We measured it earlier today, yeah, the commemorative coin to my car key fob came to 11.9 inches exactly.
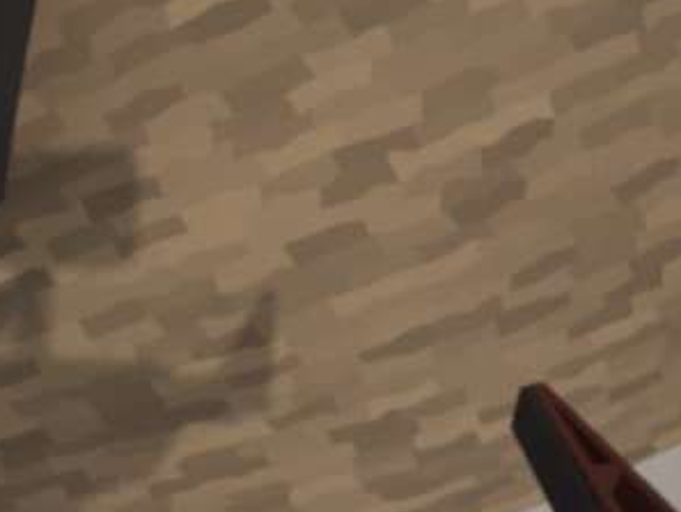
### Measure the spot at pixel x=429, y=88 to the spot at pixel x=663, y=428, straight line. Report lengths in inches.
Just about 8.6 inches.

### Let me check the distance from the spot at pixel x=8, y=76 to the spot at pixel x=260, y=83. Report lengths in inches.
That's roughly 3.4 inches.

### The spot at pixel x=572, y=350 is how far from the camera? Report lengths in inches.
I'd estimate 11.8 inches.

